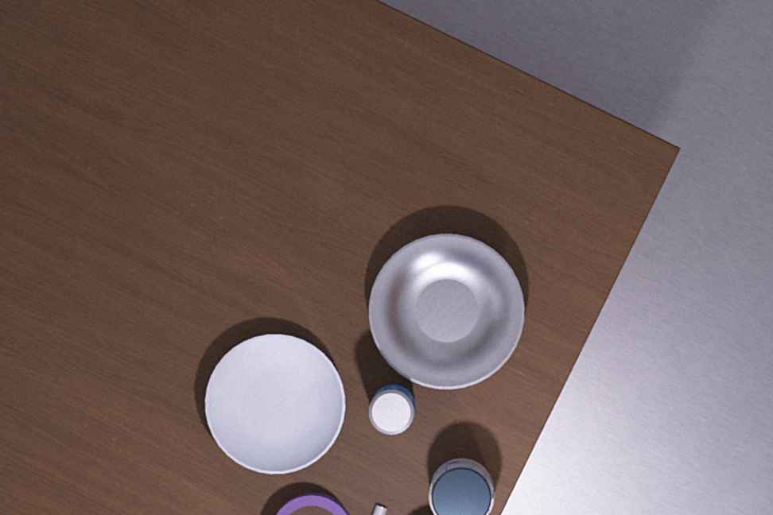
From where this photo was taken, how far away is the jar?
495 cm
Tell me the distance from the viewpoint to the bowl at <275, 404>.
508 cm
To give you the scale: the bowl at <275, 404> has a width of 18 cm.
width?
18 cm
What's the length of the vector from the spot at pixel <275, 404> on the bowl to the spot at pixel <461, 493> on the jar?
30 cm
